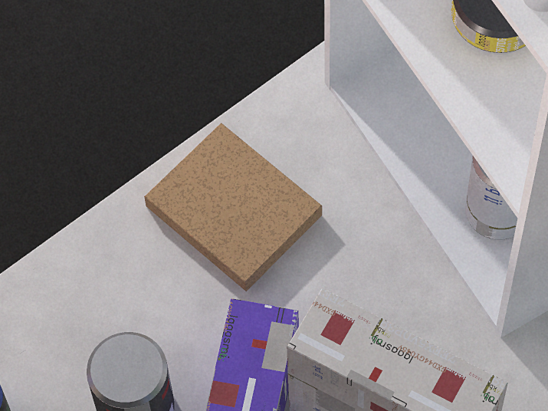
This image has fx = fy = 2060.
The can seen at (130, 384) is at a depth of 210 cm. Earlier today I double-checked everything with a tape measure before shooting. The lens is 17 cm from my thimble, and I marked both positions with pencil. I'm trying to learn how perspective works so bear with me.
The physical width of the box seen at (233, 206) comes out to 16 cm.
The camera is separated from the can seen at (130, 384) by 210 cm.
